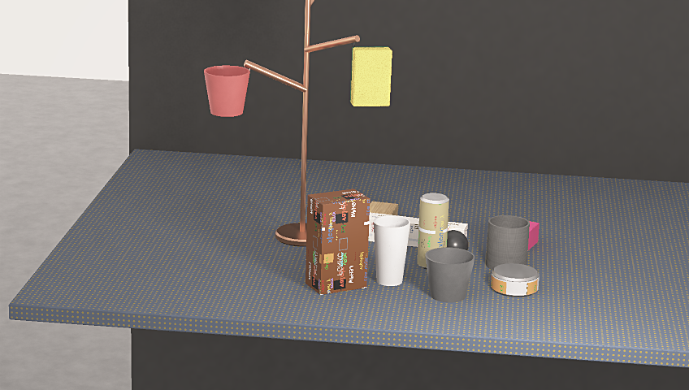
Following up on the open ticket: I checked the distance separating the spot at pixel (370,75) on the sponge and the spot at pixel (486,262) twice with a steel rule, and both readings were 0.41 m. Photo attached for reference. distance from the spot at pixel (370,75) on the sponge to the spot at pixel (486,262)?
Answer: 0.41 m
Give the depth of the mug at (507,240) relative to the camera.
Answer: 3.03 m
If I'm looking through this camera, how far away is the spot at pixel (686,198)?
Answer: 3.5 m
